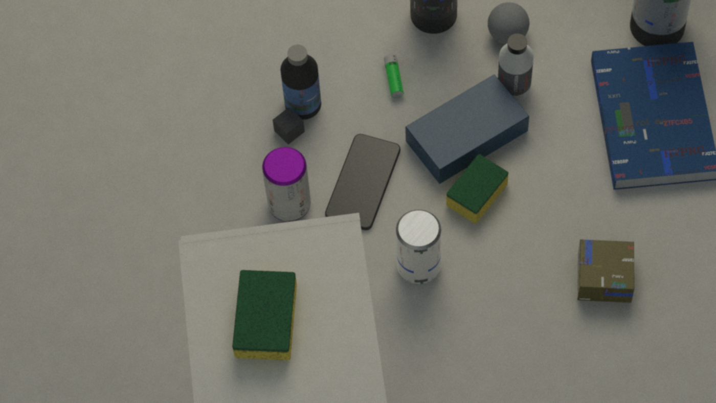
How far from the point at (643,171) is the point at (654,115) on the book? 10 cm
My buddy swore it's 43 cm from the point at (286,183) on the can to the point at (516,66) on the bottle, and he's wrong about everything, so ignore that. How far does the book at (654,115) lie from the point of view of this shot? 290 cm
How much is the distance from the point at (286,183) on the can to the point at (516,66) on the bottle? 41 cm
